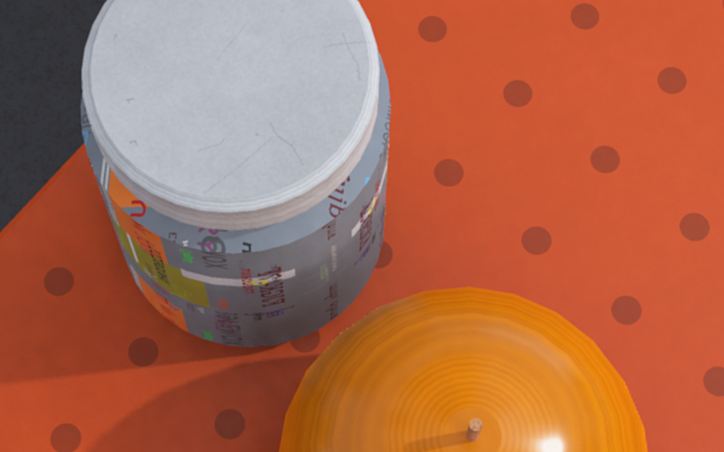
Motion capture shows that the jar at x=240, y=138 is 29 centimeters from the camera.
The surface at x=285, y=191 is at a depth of 28.8 centimeters.
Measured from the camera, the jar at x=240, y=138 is 29 centimeters away.
